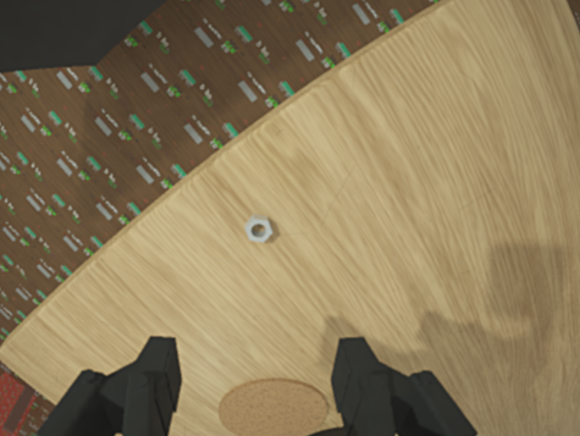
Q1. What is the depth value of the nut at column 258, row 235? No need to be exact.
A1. About 19 centimetres.

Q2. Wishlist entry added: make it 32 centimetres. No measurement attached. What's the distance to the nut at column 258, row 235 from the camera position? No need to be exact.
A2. About 19 centimetres.

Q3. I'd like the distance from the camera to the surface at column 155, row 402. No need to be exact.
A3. About 8 centimetres.

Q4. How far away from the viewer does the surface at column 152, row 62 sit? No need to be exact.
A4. About 85 centimetres.

